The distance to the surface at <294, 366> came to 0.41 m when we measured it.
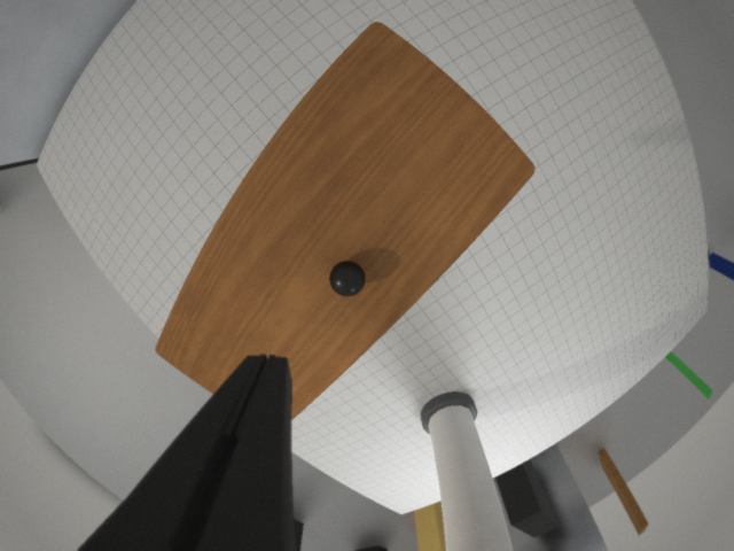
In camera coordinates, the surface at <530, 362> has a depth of 0.42 m.
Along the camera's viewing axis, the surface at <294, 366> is 0.41 m out.
